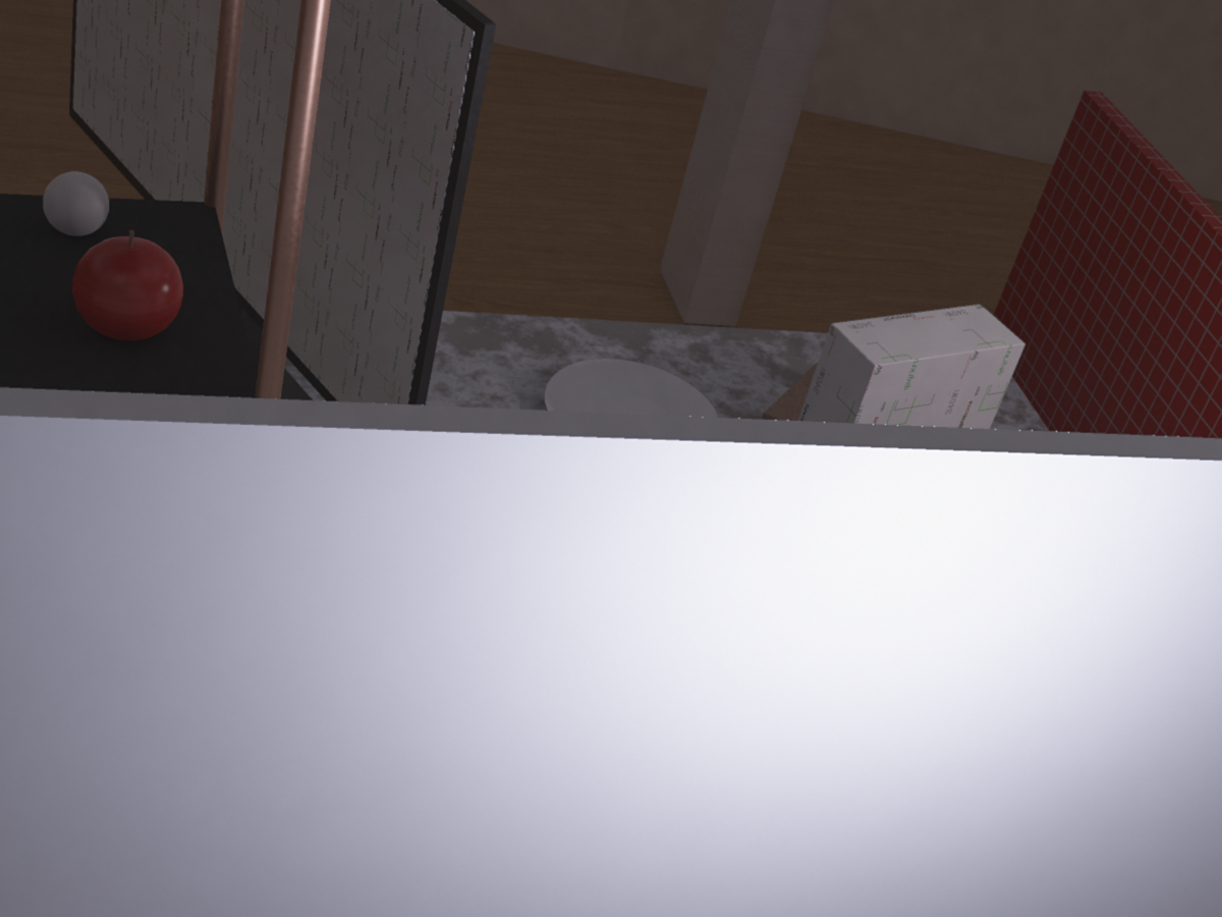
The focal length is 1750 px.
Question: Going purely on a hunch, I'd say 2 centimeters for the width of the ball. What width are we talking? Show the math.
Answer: Distance ≈ 108.5 cm
Opposite edges: (43, 204), (108, 204)
Span in pixels = 108 − 43 = 65 px
Physical span = distance × span in pixels ÷ focal length = 108.5 × 65 ÷ 1750 = 4.0 cm
